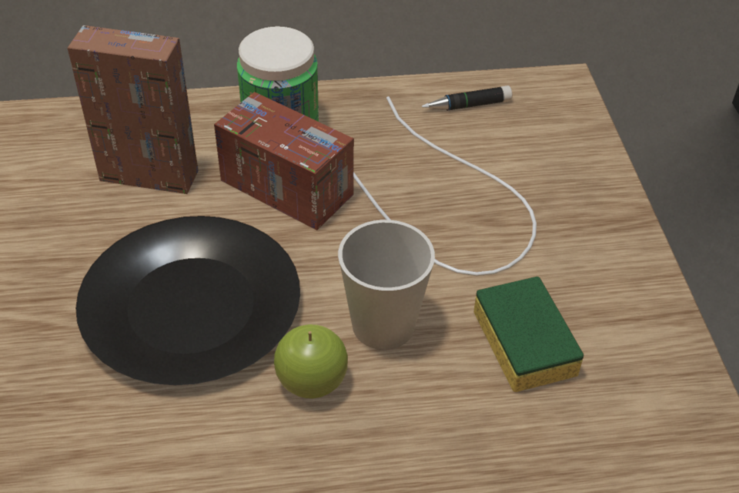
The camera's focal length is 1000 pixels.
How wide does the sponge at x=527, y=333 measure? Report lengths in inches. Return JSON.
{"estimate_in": 2.6}
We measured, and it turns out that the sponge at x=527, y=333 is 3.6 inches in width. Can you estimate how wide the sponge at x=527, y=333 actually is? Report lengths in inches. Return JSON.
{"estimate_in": 3.6}
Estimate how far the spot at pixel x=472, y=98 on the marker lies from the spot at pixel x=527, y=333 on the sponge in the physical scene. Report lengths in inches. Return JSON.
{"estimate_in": 18.5}
